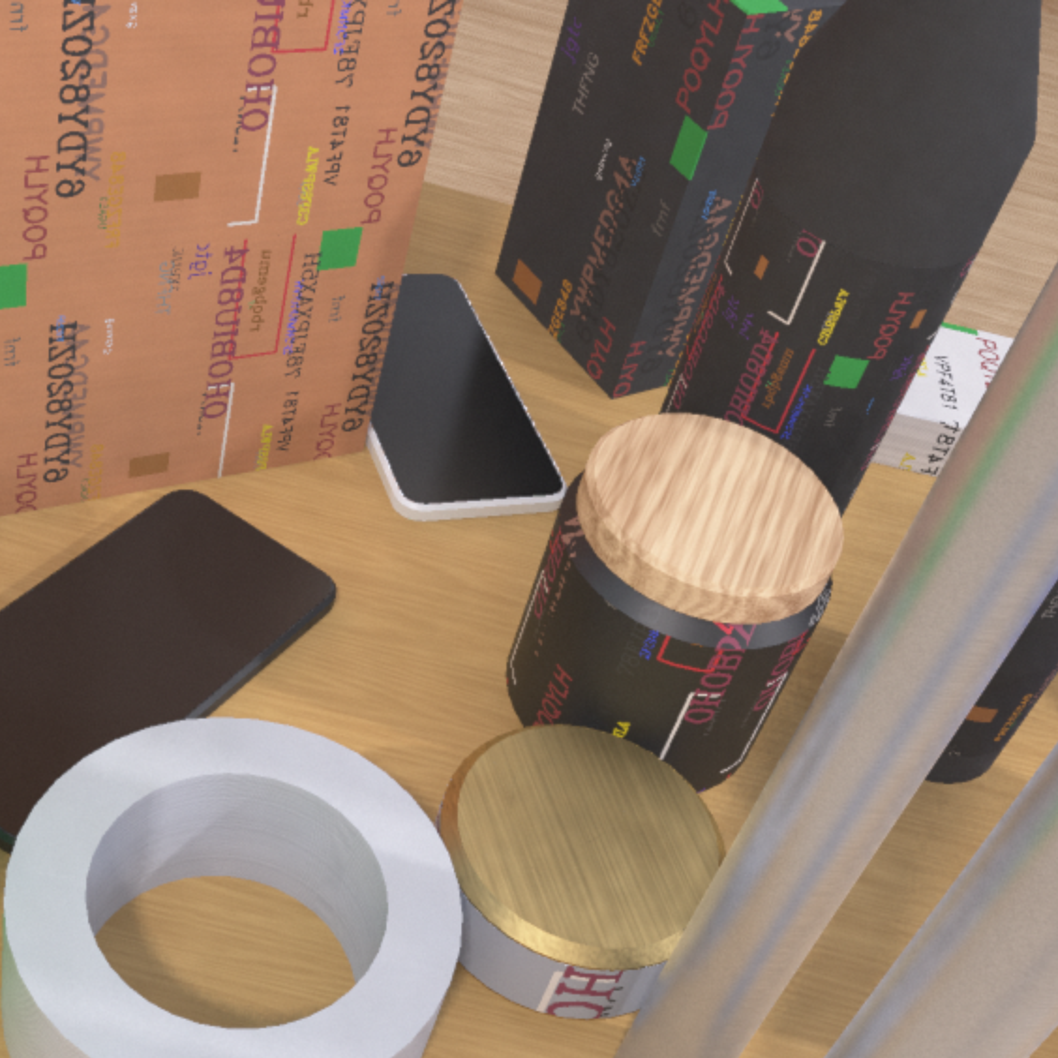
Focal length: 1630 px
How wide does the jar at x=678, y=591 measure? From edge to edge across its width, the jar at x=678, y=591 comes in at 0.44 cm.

I think there's been a mix-up: it looks like 8.2 cm, not 0.44 cm.

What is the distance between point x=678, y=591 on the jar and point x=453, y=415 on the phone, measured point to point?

Approx. 19.2 cm

